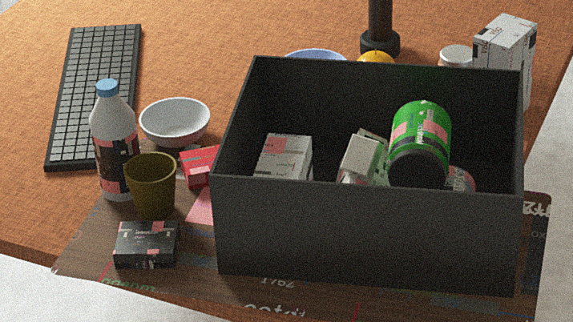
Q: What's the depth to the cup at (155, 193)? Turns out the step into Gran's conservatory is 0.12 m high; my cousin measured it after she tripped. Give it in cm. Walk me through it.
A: Physical size: about 9.9 cm
Edges: (149, 152), (149, 220)
Apparent size = 220 - 152 = 68 px
Focal length: about 1090 px
Distance = focal length * physical size / apparent size = 1090 * 9.9 / 68 = 158.7 cm
